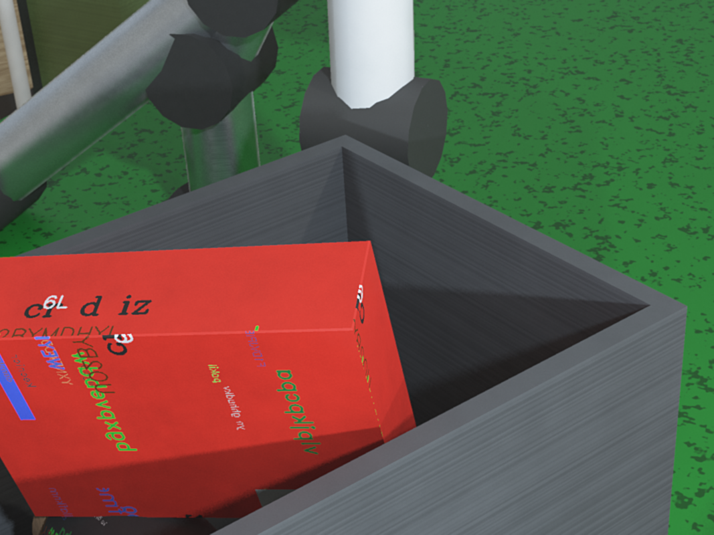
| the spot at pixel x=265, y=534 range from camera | 56.2 cm. |
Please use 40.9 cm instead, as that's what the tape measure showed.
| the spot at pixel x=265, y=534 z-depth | 40.9 cm. |
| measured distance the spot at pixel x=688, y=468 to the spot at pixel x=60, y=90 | 46 cm. |
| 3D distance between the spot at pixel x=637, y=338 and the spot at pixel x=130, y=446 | 19.3 cm. |
